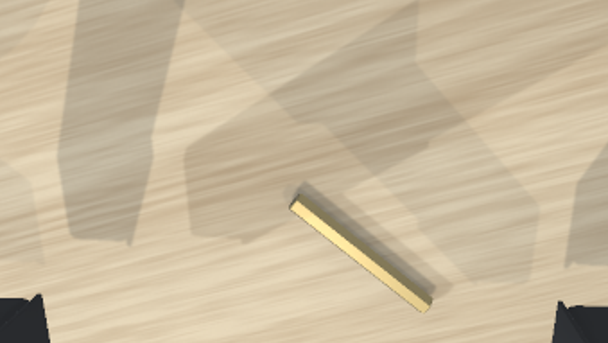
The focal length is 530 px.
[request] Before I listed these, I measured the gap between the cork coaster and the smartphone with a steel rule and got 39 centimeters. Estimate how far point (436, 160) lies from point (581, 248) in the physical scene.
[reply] 4.1 centimeters
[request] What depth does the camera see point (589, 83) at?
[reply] 10.6 centimeters
